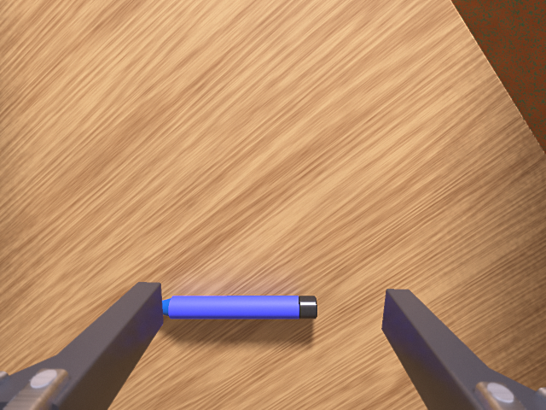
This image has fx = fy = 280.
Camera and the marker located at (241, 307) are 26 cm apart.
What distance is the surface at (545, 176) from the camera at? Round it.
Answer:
about 25 cm
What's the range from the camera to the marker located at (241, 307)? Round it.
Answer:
26 cm
